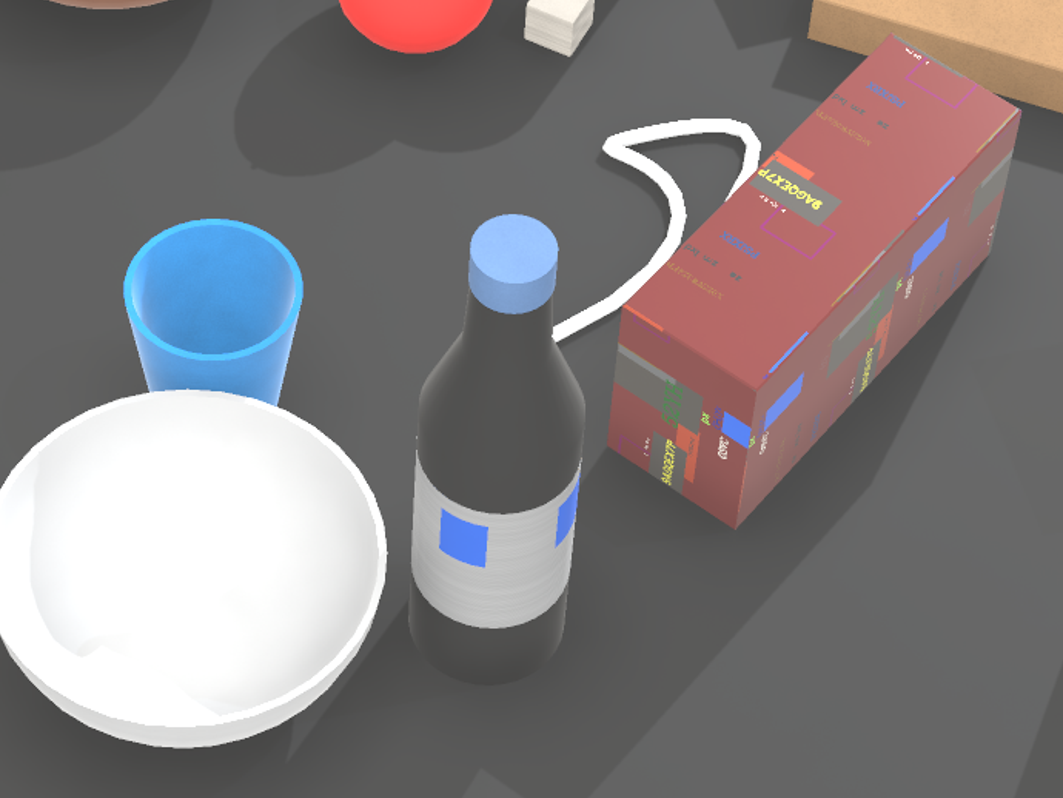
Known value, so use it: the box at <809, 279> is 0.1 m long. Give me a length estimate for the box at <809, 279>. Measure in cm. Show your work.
True size ≈ 10.0 cm, as given
There's nothing to calculate: the length is 10.0 cm.
